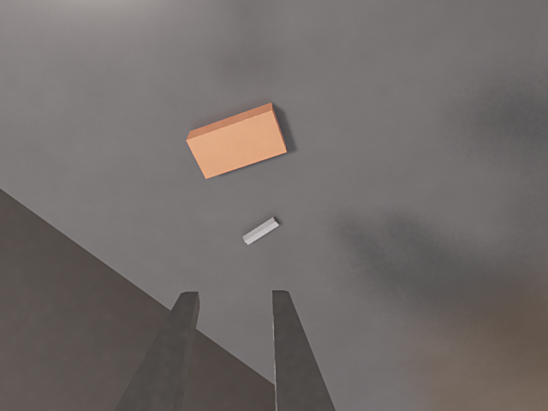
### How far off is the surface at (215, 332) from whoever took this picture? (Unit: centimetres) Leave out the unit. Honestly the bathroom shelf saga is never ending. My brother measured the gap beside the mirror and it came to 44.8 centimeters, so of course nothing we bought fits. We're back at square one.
37.9

